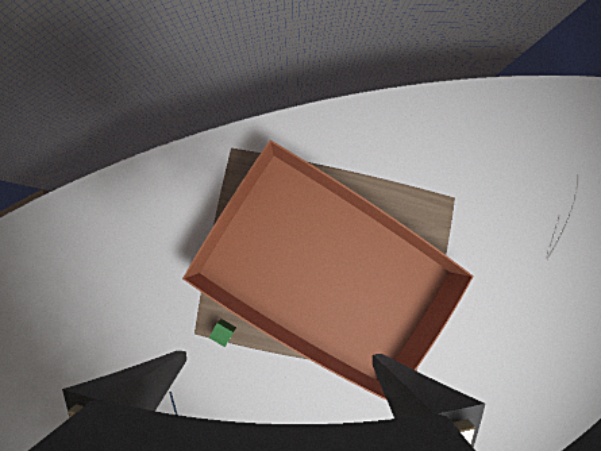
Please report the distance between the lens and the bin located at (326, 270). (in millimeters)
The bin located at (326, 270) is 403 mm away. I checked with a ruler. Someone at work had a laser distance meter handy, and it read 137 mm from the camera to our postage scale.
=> 403
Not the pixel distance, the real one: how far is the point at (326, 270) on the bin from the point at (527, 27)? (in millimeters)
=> 1031
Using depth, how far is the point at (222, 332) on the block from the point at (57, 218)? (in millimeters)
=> 333
